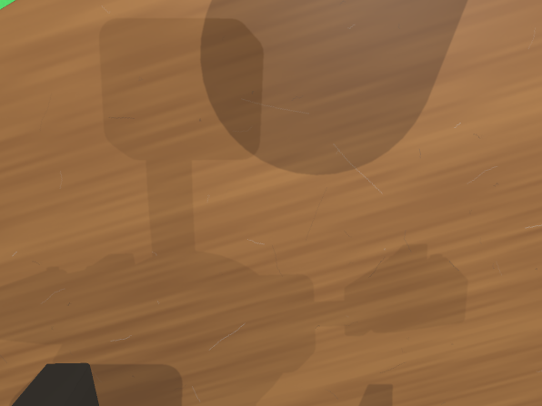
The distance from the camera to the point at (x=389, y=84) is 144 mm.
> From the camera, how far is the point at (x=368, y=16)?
Approximately 138 mm
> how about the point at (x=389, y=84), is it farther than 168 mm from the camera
No
